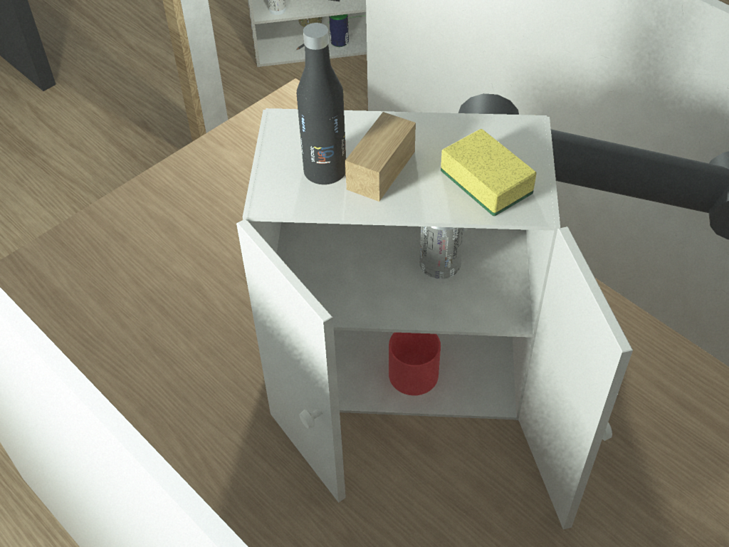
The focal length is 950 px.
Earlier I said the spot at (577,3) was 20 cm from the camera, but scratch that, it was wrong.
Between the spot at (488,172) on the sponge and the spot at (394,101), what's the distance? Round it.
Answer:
about 119 cm
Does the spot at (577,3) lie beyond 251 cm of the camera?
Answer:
nope
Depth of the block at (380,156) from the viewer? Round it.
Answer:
about 126 cm
